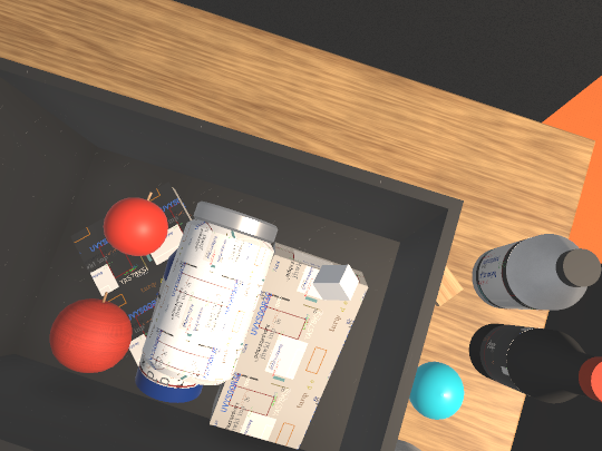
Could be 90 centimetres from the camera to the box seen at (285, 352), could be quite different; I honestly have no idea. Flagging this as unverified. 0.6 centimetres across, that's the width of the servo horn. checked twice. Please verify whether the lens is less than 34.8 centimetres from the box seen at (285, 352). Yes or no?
No.
